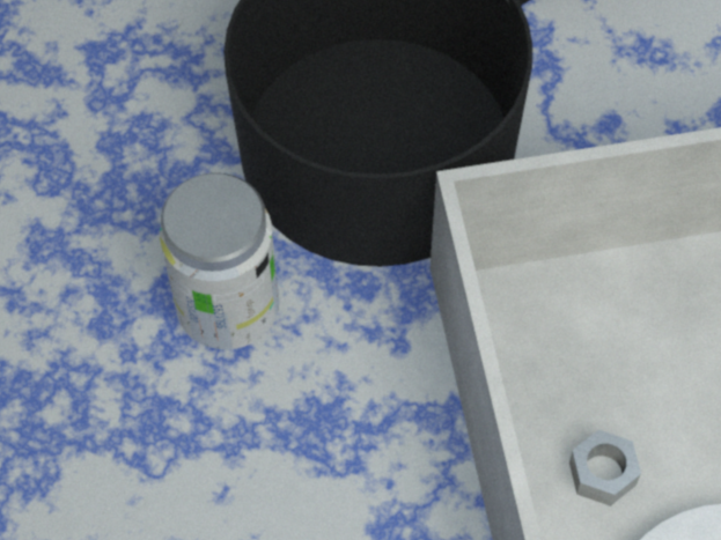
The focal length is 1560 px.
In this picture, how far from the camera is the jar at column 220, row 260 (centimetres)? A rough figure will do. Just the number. 94
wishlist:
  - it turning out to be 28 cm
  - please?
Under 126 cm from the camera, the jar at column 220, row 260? yep
